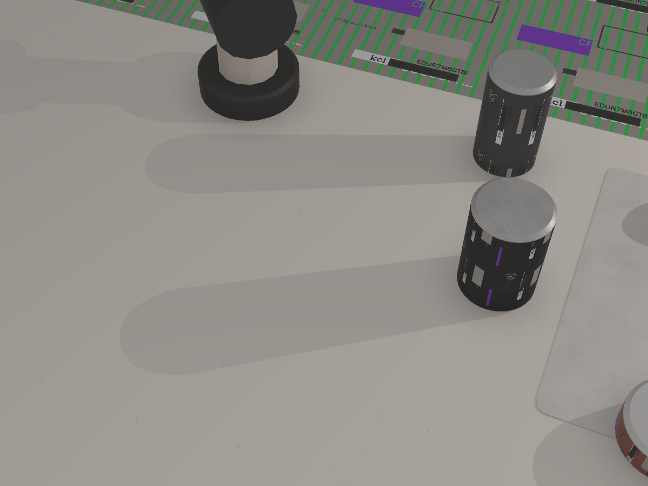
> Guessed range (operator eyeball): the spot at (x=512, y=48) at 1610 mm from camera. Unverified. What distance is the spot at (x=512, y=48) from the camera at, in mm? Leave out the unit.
2104
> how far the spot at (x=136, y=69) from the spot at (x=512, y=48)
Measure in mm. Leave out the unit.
1249
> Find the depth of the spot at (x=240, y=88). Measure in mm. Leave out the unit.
994
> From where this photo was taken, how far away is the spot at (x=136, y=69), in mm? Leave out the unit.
1064
